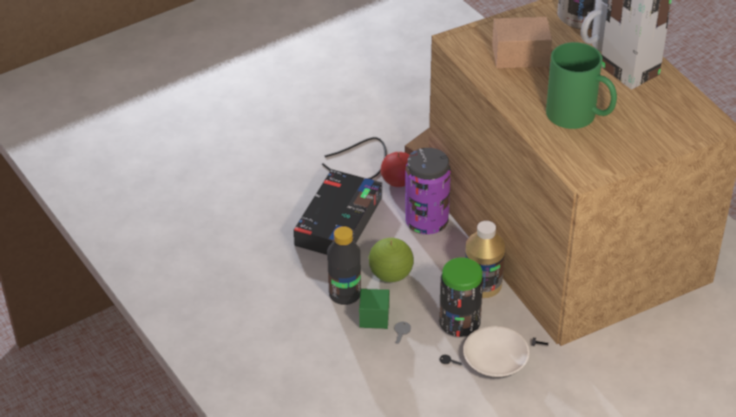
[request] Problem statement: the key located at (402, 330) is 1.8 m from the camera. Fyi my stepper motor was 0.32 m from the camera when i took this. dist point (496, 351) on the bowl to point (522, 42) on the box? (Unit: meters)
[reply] About 0.4 m.
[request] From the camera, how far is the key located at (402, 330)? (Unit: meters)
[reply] 1.8 m.
